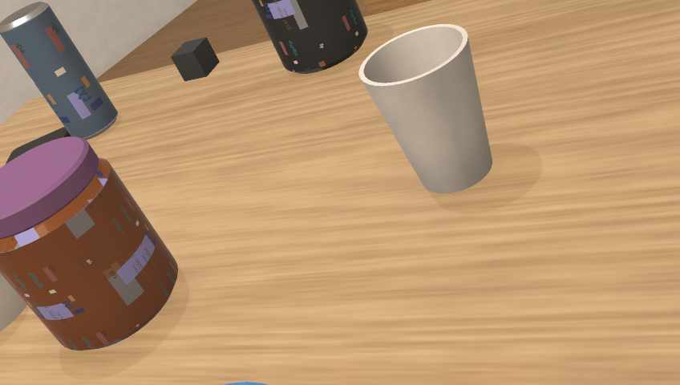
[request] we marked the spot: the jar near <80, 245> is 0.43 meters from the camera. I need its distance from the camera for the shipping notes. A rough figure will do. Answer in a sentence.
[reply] Relative to the camera, the jar near <80, 245> sits at a depth of 0.43 meters.
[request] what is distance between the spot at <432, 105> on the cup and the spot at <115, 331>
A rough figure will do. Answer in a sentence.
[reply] The vector from the spot at <432, 105> on the cup to the spot at <115, 331> has a length of 0.23 meters.
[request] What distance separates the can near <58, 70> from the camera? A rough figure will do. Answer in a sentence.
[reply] The distance from the camera to the can near <58, 70> is 0.73 meters.
